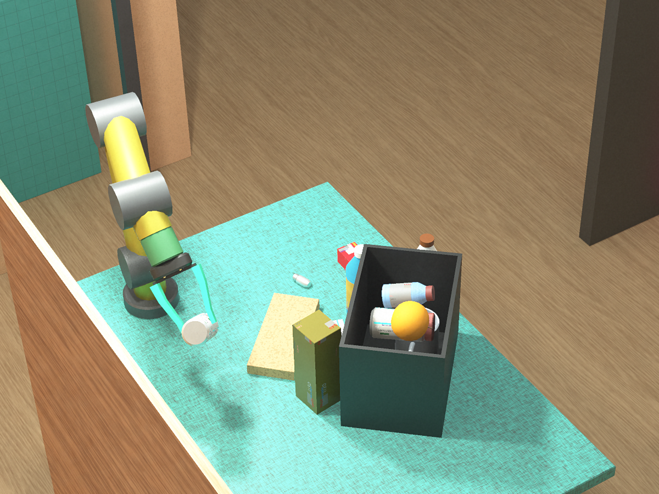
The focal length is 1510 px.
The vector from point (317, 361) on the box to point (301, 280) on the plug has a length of 40 centimetres.
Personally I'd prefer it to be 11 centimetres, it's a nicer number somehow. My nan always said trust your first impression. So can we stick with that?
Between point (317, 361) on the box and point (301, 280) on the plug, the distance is 40 centimetres.
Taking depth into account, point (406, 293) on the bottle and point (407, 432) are 27 centimetres apart.
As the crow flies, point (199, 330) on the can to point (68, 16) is 204 centimetres.
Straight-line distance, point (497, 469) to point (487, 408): 16 centimetres.
